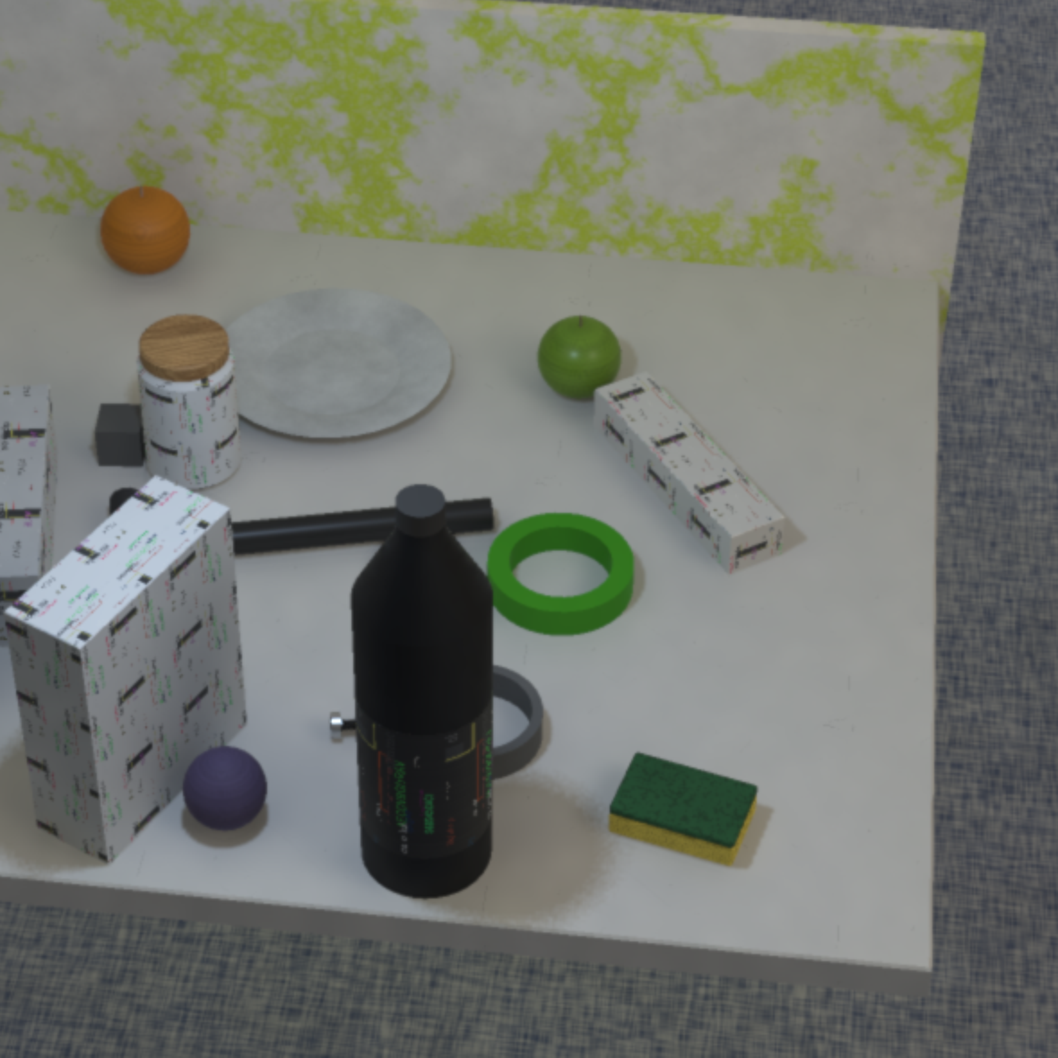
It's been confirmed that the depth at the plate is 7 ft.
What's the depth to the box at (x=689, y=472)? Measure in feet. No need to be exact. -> approximately 7 ft
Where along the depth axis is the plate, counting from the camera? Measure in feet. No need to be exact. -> 7 ft
